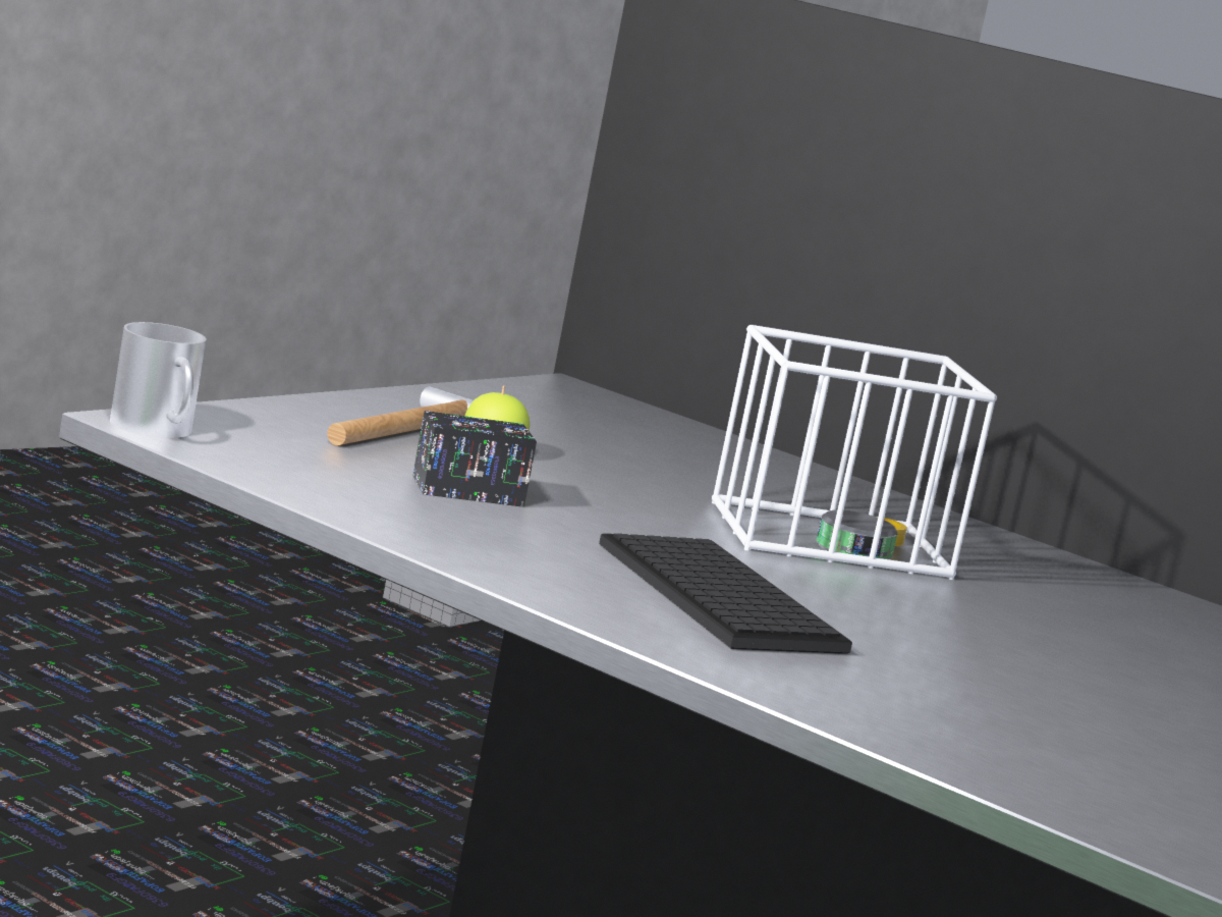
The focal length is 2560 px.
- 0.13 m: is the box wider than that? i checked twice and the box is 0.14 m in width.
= yes
